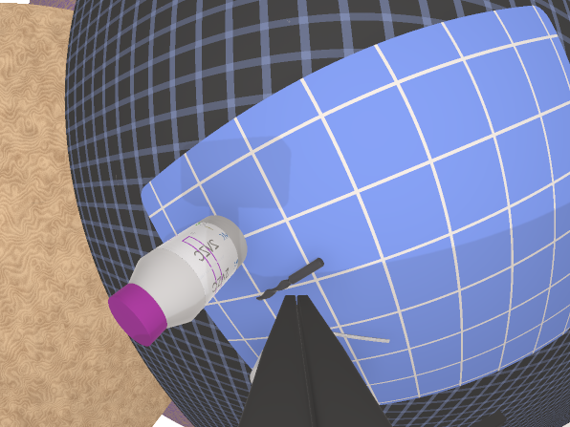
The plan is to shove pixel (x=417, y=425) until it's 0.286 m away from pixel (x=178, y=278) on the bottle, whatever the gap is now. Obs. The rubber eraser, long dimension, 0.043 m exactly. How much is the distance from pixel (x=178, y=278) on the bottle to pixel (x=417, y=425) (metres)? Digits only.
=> 0.371
